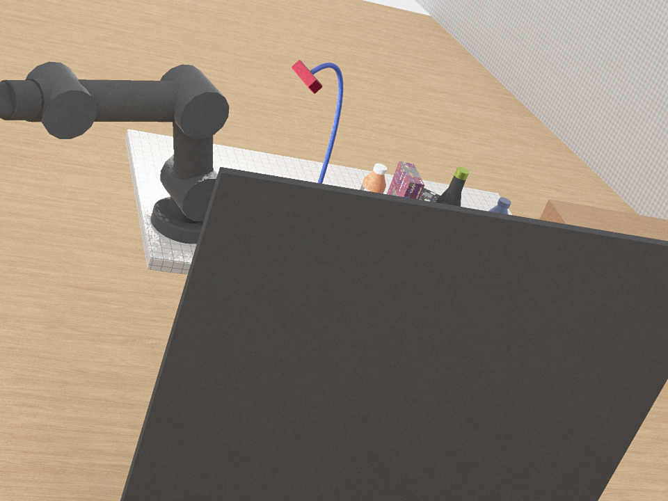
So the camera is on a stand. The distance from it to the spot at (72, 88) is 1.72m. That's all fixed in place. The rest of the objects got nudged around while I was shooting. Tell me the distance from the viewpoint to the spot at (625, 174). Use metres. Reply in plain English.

The distance from the camera to the spot at (625, 174) is 4.64m.

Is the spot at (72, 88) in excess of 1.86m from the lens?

no

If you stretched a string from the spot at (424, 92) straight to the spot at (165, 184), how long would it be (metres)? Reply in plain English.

From the spot at (424, 92) to the spot at (165, 184) it is 3.15m.

